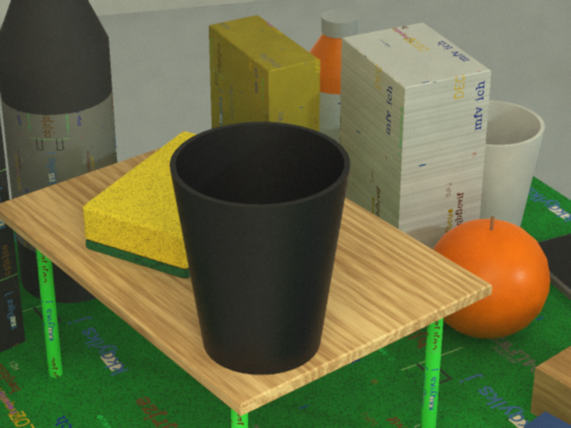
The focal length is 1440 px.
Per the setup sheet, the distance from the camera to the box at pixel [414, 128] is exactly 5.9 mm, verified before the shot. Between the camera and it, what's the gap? That 5.9 mm doesn't fit this picture. I'd estimate 968 mm.
